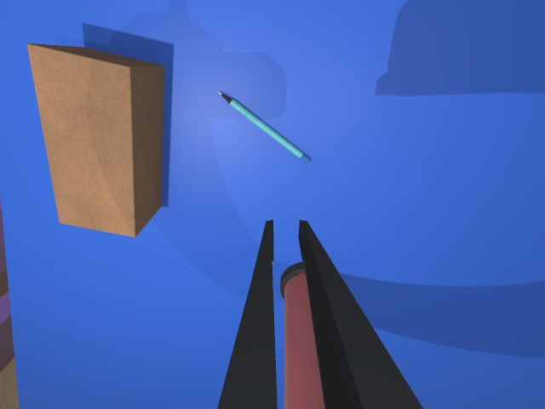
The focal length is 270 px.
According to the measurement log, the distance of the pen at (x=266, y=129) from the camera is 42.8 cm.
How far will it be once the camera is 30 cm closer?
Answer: Going by the figure you gave, it's 12.8 cm.
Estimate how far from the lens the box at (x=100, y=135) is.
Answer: 34.7 cm.
